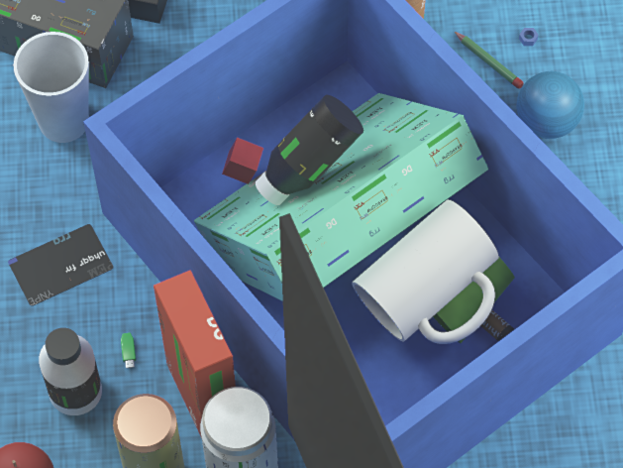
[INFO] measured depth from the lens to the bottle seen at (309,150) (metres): 1.8
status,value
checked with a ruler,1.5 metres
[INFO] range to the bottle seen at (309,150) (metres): 1.5
